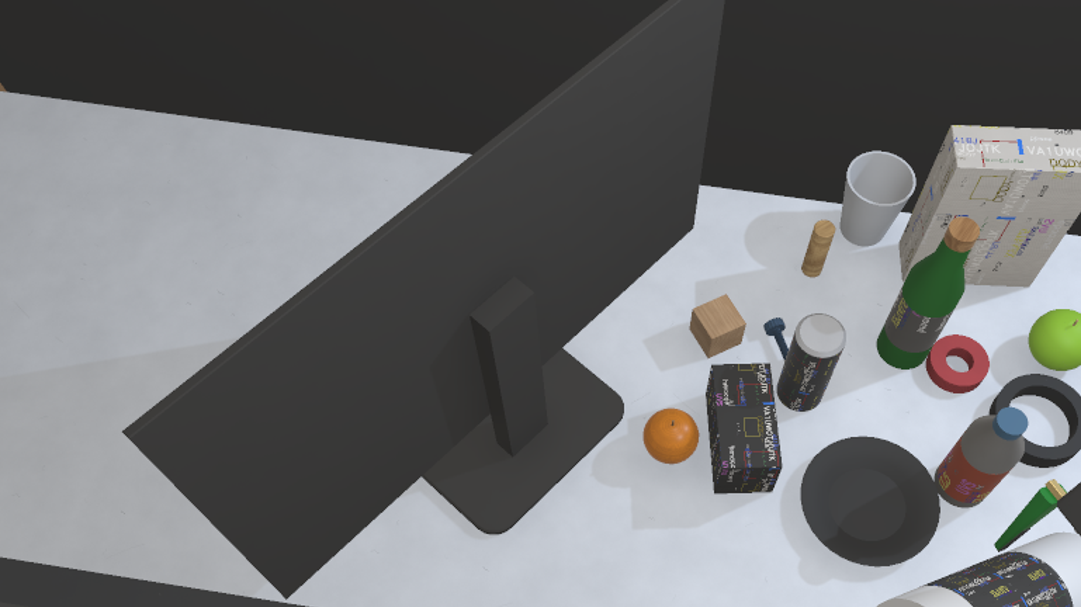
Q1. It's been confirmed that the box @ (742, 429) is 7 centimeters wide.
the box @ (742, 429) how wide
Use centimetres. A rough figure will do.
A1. From what you told me, 7 centimeters.

